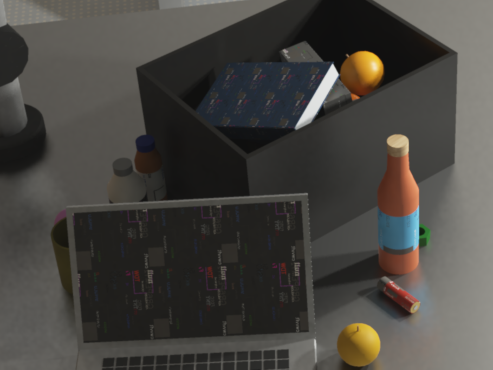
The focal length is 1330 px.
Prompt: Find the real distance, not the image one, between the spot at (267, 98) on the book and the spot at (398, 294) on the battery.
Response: My estimate is 0.36 m.

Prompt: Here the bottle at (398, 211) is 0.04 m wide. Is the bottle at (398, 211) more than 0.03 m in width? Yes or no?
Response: Yes

